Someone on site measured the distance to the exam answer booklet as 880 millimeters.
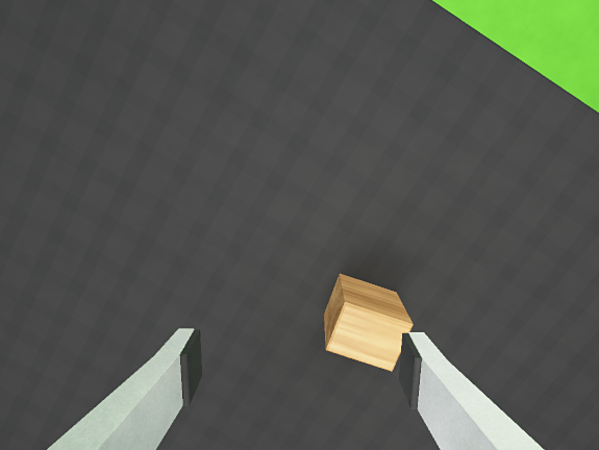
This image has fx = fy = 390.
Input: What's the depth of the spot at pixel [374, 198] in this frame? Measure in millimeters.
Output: Approx. 293 millimeters
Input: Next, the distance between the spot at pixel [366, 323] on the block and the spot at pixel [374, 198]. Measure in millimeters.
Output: Approx. 93 millimeters
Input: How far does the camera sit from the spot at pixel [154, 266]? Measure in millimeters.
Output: Approx. 311 millimeters
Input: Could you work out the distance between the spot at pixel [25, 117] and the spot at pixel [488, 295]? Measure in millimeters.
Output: Approx. 373 millimeters
